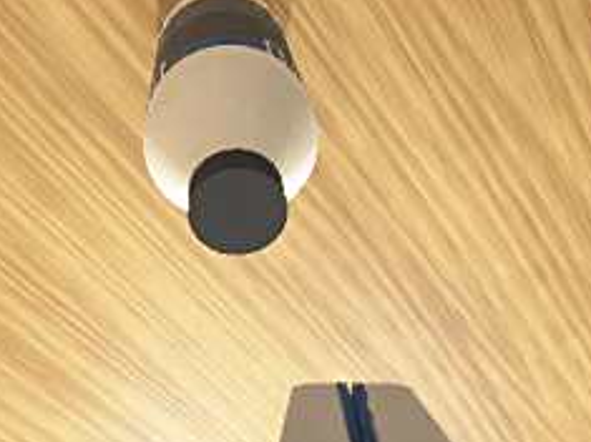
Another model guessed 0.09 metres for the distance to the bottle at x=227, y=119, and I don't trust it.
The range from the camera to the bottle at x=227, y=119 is 0.2 metres.
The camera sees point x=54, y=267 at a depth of 0.37 metres.
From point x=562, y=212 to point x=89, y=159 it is 0.27 metres.
